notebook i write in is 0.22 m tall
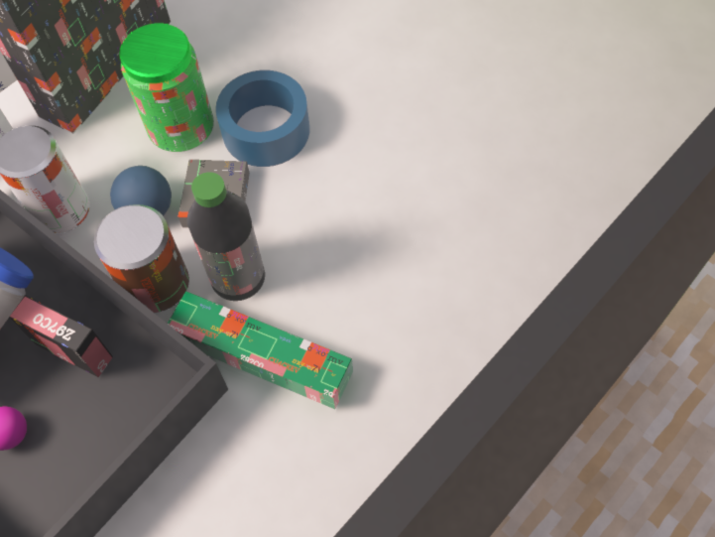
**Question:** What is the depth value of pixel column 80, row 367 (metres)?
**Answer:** Somewhere near 0.871 m.

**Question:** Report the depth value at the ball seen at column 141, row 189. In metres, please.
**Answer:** It's 0.906 m away.

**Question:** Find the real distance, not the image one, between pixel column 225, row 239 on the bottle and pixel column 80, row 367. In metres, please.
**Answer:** Just about 0.221 m.

